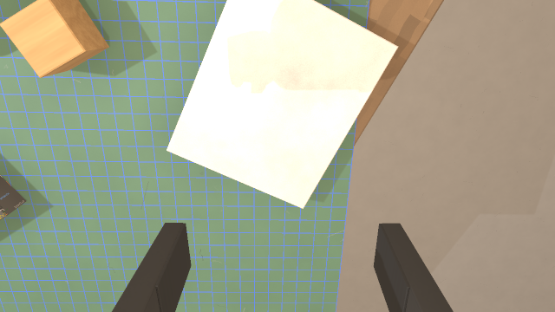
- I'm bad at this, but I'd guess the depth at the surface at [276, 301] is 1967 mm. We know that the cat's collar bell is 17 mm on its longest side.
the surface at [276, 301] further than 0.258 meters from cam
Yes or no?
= Yes.
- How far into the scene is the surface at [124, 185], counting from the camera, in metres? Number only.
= 0.33
